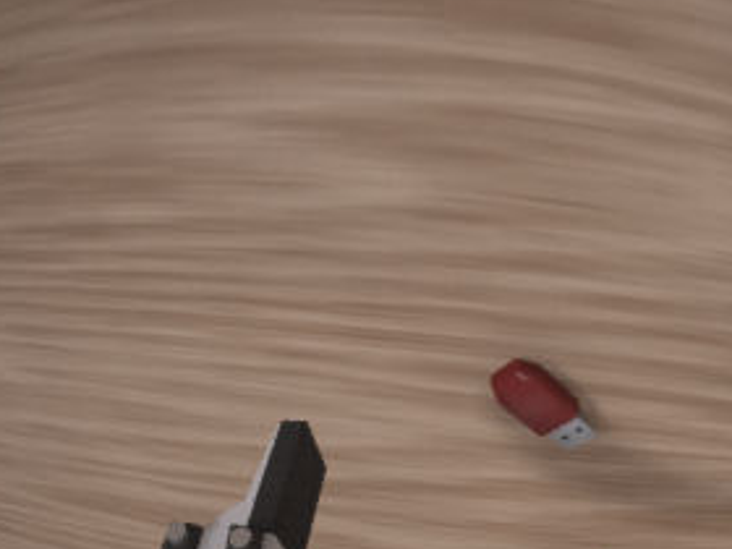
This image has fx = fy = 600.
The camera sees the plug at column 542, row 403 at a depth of 16 cm.
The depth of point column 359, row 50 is 13 cm.
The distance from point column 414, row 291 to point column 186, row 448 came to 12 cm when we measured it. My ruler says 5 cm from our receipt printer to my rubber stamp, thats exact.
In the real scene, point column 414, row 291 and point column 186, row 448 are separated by 12 cm, point to point.
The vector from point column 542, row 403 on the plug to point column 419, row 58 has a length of 10 cm.
